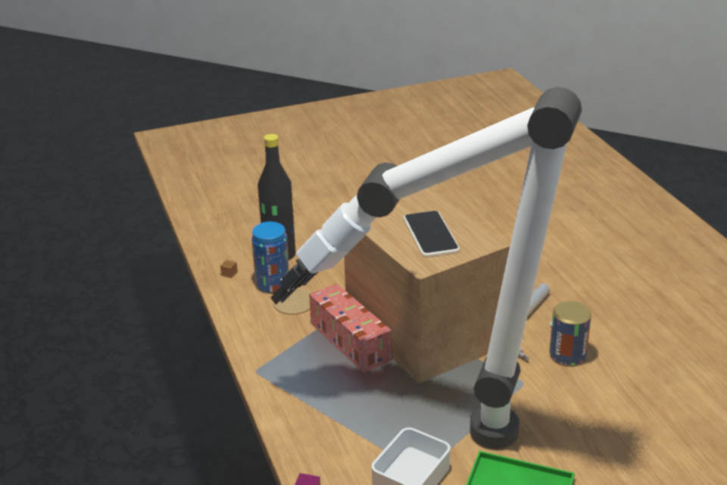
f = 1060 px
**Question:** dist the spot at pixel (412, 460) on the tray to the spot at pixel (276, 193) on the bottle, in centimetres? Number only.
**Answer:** 73

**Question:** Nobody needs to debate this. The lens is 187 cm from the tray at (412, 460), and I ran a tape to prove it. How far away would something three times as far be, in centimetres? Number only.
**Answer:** 561

